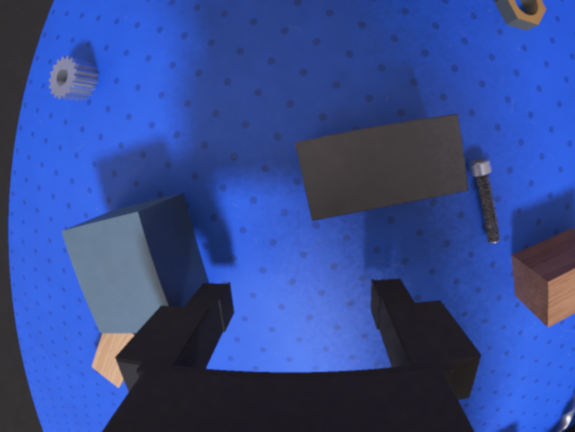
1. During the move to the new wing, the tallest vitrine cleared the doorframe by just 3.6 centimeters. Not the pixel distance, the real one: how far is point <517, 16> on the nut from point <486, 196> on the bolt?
roughly 10.5 centimeters
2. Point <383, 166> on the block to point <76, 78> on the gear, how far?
roughly 17.6 centimeters
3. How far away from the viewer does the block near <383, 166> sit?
roughly 12 centimeters
